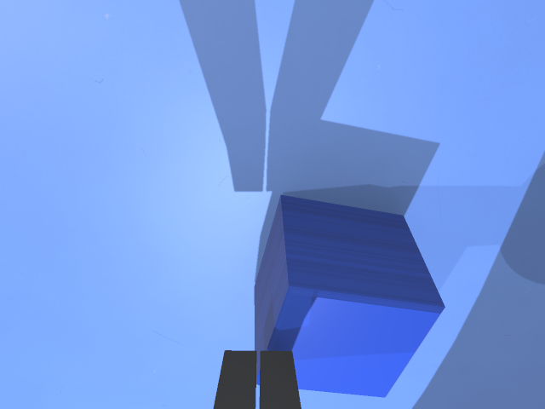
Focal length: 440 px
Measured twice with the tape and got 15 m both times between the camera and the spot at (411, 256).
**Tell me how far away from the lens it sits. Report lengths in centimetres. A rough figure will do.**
Roughly 15 cm. The 15 m figure must have the wrong number or unit.

